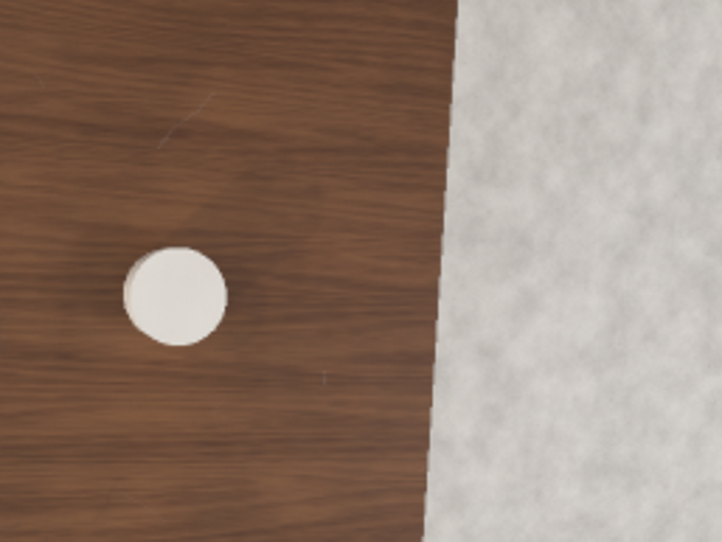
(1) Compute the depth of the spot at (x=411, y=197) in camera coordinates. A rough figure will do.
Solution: around 39 centimetres
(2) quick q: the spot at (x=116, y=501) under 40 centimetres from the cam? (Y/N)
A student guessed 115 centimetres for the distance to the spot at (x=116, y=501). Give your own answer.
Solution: Y
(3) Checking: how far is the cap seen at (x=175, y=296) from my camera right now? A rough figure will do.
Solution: around 33 centimetres
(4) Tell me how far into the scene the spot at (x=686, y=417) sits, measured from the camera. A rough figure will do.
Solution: around 163 centimetres
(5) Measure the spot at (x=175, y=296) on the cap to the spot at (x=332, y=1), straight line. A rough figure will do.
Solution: around 14 centimetres
